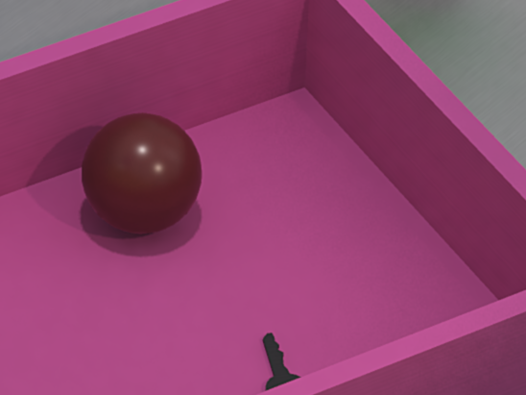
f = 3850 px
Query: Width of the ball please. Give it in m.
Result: About 0.06 m
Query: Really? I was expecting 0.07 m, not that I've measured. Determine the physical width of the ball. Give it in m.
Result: About 0.06 m
